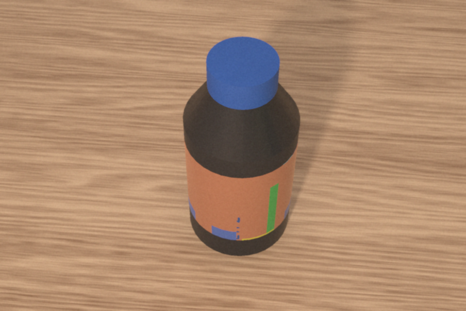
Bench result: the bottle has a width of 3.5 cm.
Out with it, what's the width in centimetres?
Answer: 3.5cm
